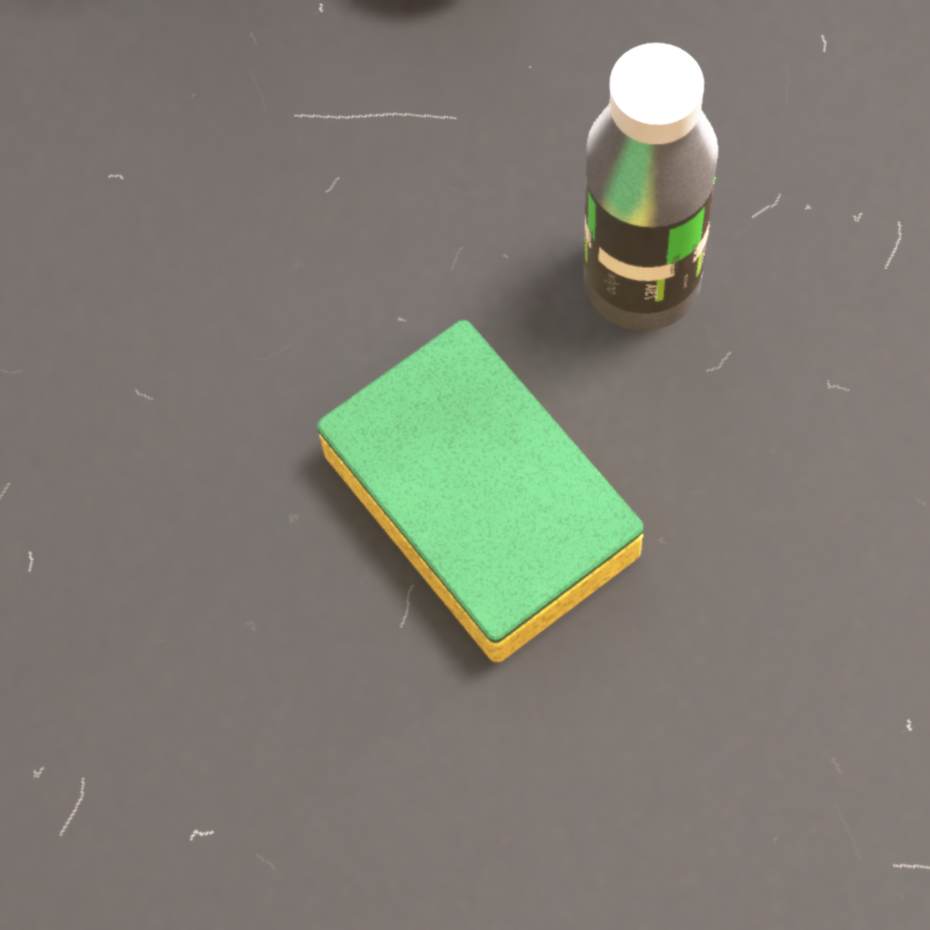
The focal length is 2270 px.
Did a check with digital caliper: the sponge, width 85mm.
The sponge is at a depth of 952mm.
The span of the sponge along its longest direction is 128mm.
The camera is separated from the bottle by 904mm.
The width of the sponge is 85mm.
